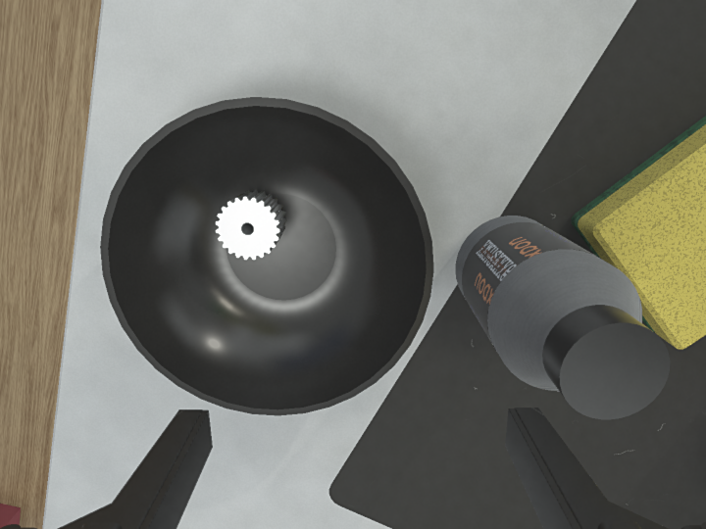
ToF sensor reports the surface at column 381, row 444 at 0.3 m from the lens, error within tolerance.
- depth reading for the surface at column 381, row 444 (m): 0.3
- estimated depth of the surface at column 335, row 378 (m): 0.249
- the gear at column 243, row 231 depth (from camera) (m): 0.234
